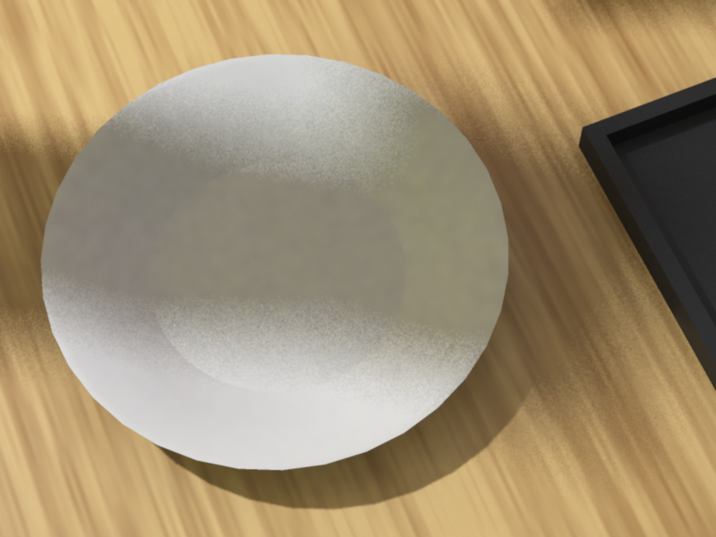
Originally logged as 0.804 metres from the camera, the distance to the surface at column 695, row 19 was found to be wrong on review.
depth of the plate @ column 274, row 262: 0.617 metres.
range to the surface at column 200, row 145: 0.633 metres.
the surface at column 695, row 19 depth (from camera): 0.669 metres.
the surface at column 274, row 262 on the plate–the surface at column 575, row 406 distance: 0.12 metres.
